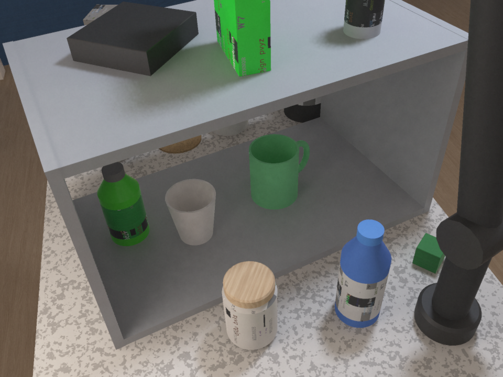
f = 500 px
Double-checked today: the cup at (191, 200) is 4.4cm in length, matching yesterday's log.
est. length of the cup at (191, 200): 4.4cm.
